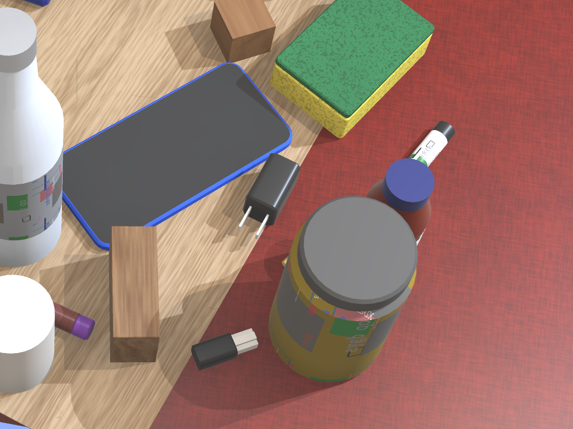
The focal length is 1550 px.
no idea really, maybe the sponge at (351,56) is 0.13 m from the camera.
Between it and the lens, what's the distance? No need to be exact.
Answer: 1.07 m.
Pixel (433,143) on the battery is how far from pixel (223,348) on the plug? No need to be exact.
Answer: 0.21 m.
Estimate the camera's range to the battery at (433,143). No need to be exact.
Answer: 1.07 m.
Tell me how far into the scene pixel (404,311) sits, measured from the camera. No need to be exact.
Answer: 1.03 m.
